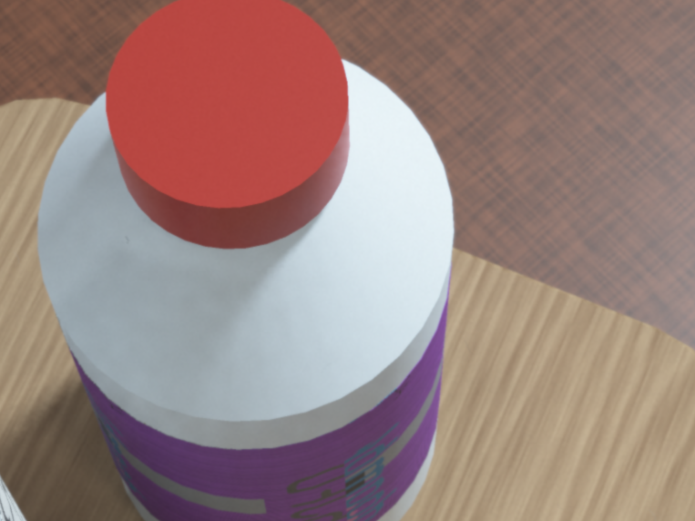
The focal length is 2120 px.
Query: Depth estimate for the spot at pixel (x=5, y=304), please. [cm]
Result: Roughly 39.1 centimetres from the viewpoint.
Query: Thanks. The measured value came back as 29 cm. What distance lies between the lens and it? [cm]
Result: You said it's 29 centimetres.
